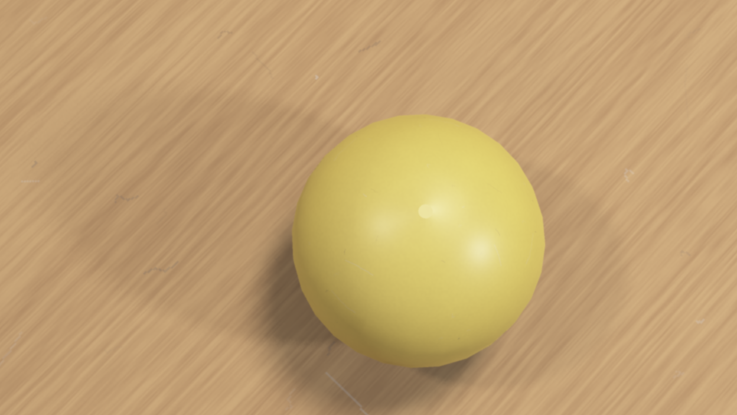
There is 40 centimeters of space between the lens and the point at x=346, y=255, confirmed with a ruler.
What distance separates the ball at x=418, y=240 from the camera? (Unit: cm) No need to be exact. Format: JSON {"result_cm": 39}
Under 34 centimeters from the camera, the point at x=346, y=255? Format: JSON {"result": false}
